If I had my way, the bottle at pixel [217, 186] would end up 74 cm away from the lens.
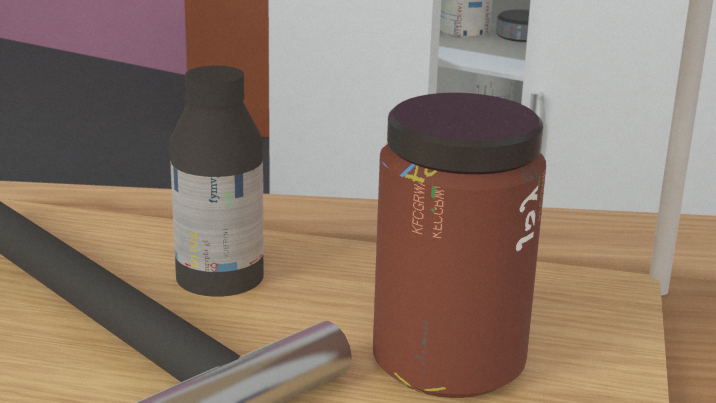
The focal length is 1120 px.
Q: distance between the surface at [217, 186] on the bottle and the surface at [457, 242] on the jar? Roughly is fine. About 15 cm
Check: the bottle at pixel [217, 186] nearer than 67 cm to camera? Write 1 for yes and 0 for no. 1
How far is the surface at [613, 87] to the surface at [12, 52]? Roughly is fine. About 227 cm
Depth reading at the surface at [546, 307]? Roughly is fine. About 60 cm
